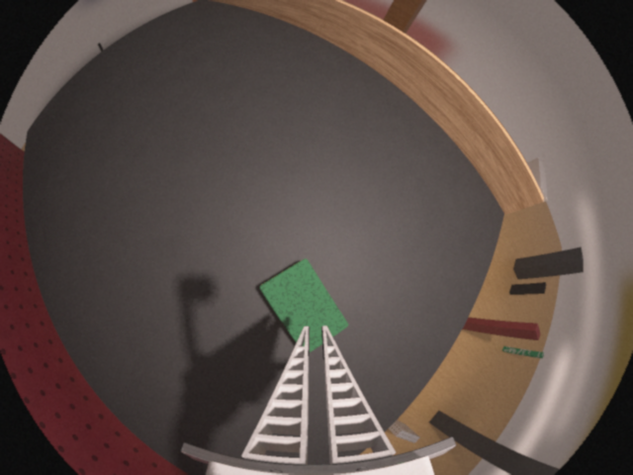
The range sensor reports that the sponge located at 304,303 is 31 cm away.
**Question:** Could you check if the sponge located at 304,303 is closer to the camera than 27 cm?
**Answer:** no

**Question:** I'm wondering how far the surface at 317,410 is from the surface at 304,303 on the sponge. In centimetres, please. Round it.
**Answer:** about 24 cm

